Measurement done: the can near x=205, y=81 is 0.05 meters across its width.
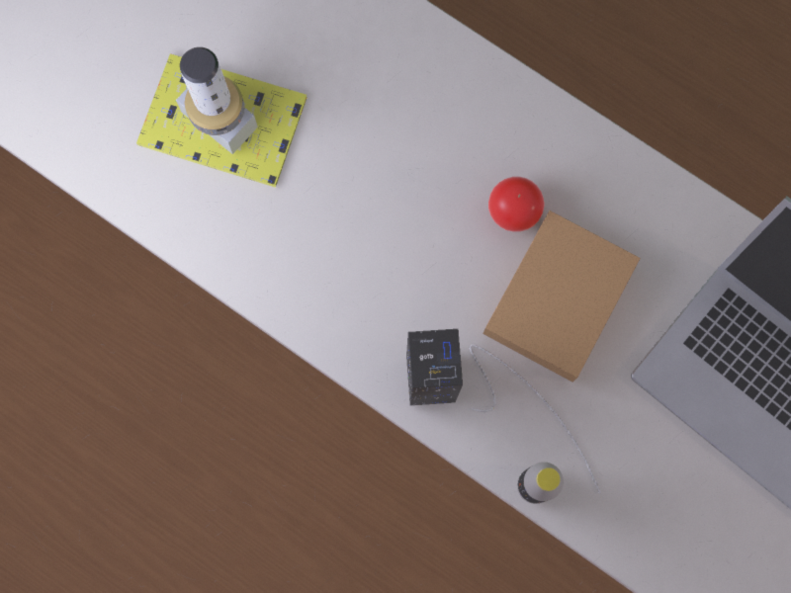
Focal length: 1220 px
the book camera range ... 1.85 meters
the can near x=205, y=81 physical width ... 0.05 meters
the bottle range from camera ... 1.6 meters
